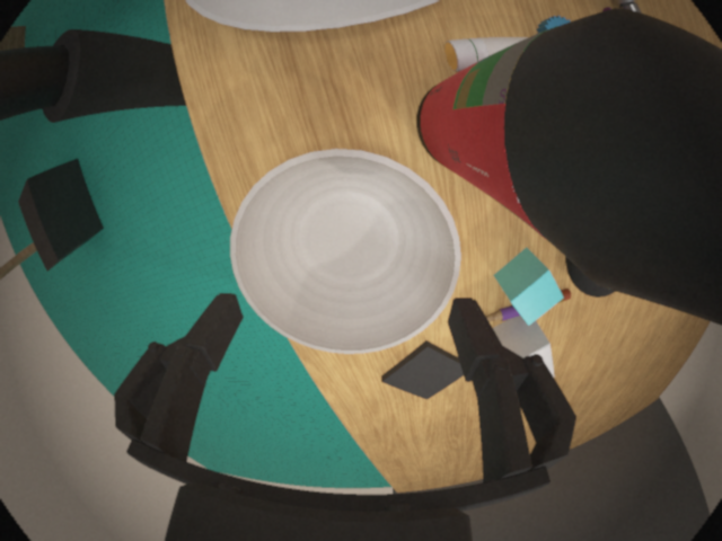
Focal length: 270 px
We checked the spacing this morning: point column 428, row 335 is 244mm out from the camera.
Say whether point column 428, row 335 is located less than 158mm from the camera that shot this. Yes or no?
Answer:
No.
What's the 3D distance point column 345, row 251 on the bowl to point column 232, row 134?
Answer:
Around 121mm.
